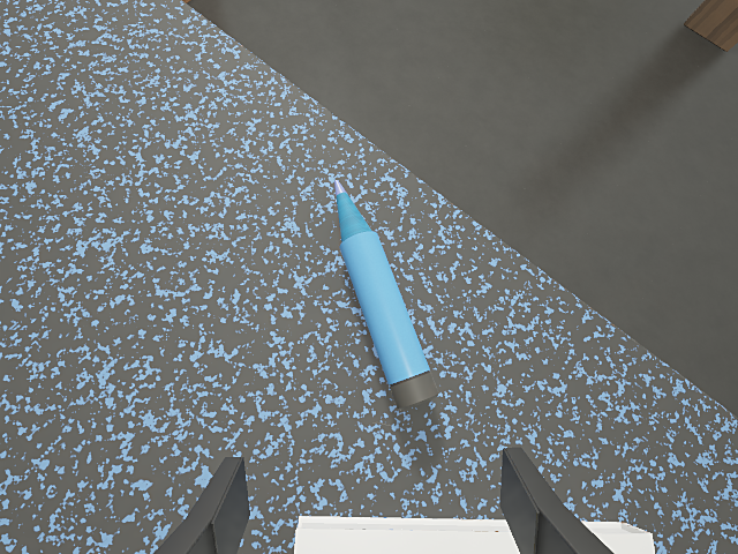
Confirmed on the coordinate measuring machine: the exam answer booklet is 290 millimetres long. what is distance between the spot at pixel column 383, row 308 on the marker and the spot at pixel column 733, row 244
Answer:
1277 millimetres
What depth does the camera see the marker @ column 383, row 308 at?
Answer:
162 millimetres
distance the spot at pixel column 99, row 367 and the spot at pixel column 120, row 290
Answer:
33 millimetres
